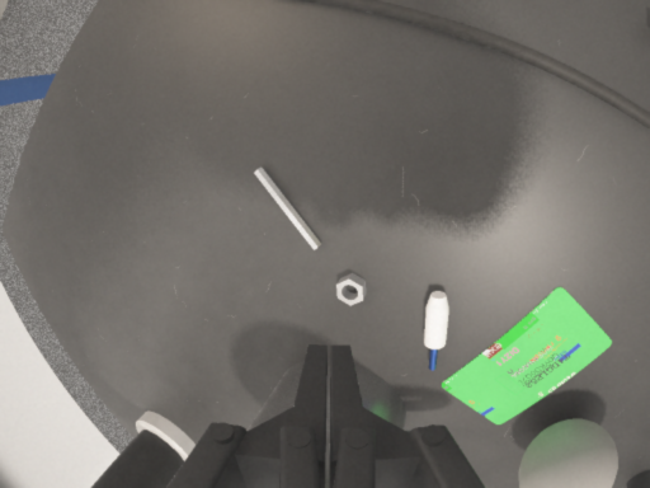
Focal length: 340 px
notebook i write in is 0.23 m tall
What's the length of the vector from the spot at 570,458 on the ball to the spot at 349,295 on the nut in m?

0.148 m

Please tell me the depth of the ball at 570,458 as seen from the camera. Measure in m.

0.114 m

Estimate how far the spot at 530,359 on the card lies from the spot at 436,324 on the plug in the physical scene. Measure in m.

0.06 m

